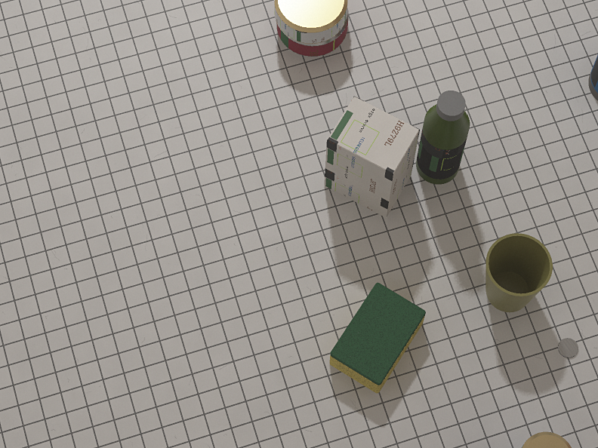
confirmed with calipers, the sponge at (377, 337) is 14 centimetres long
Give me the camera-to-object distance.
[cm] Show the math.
Physical size = 14.0 cm (given)
Endpoints: (351, 377), (402, 297)
Size in pixels = √((402 - 351)² + (377 - 297)²) = 95 px
Focal length ≈ 1510 px
Depth = focal length × physical size / size in pixels = 1510 × 14.0 / 95 = 222.5 cm
